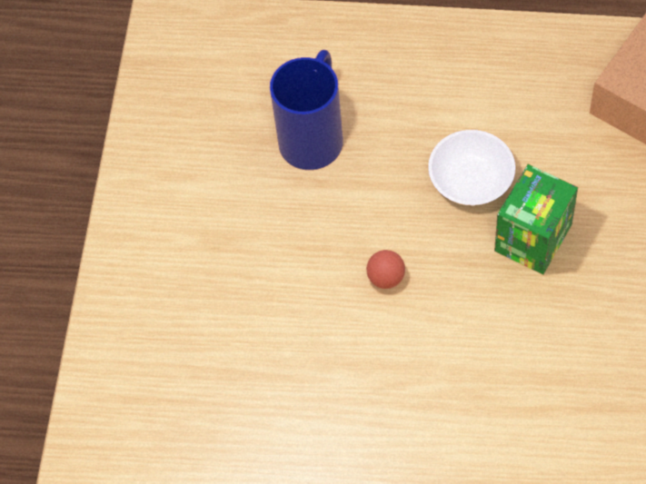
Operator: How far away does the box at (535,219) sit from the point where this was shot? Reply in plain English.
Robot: 1.56 meters from the camera.
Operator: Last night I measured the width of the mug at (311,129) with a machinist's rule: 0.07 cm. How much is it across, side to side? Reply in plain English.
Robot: Roughly 0.07 meters. The 0.07 cm figure must have the wrong number or unit.
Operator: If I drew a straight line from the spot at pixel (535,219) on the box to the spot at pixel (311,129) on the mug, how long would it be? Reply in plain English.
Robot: Around 0.25 meters, point to point.
